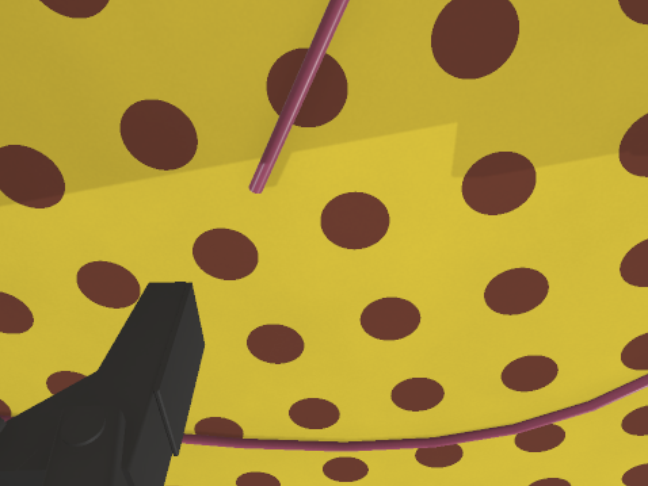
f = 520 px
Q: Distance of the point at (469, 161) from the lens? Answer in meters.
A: approx. 0.113 m
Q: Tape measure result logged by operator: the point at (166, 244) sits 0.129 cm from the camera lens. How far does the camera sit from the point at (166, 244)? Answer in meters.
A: That 0.129 cm doesn't fit this picture. I'd estimate 0.129 m.
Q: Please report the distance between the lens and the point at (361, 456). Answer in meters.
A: approx. 0.181 m
